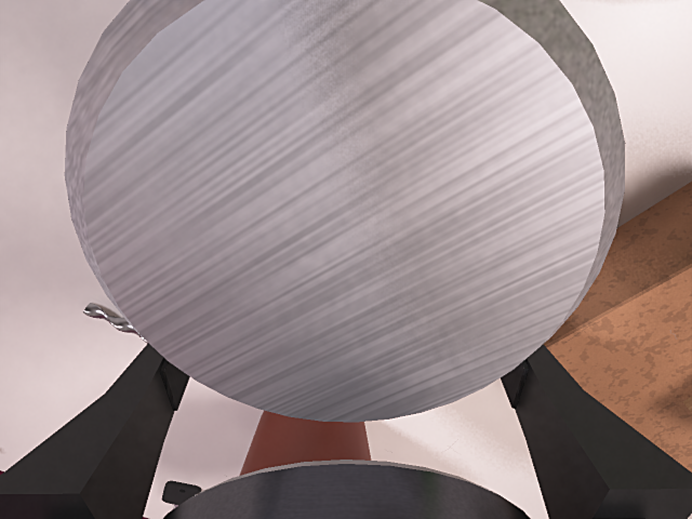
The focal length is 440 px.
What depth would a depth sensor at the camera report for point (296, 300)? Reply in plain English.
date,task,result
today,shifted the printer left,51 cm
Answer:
The depth is 5.4 cm.
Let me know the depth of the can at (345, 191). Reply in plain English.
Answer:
Approximately 4.6 cm.
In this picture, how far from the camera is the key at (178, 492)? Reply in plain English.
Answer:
Around 29.7 cm.
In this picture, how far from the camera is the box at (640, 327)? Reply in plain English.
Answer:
Close to 16.7 cm.
